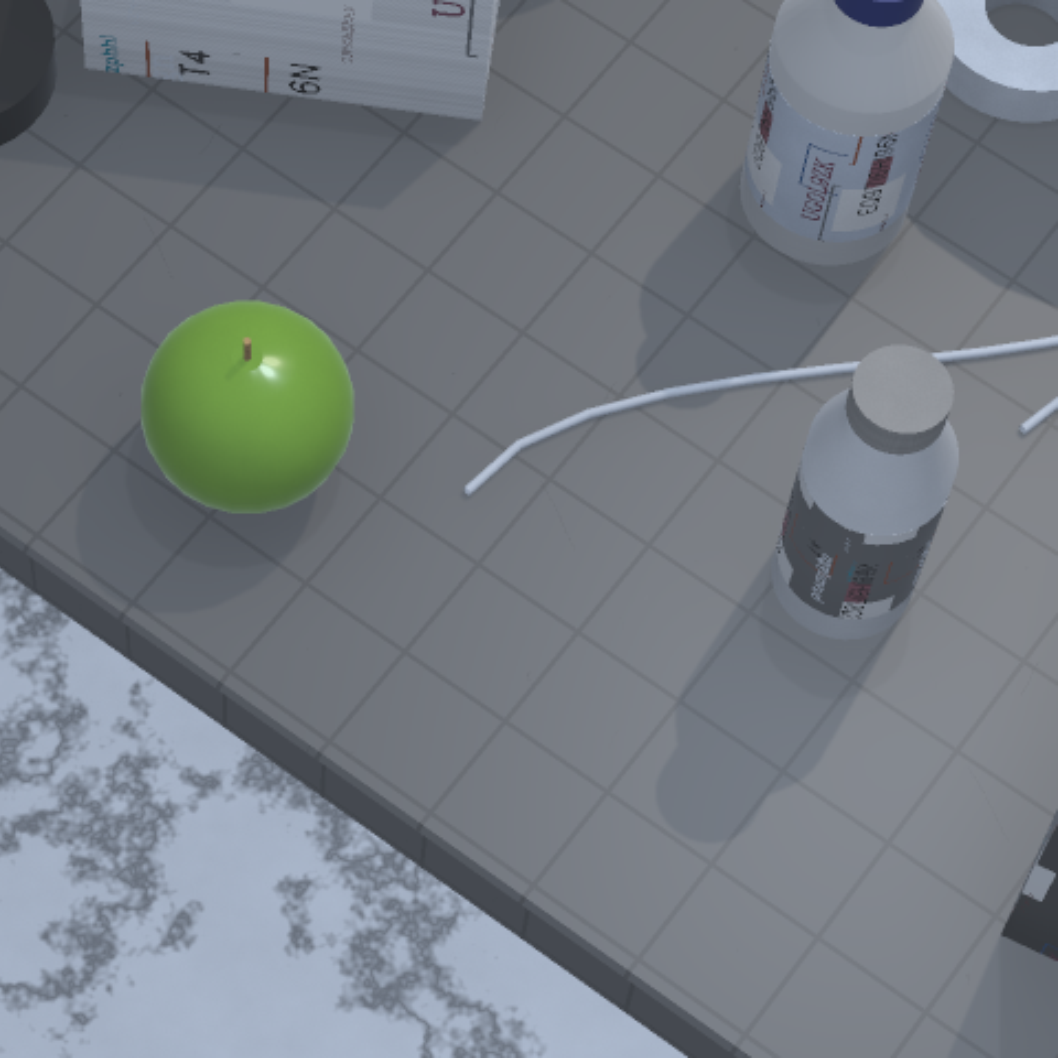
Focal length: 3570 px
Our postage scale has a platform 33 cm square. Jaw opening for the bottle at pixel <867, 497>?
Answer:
approx. 4.4 cm
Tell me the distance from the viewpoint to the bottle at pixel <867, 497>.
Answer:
approx. 106.8 cm
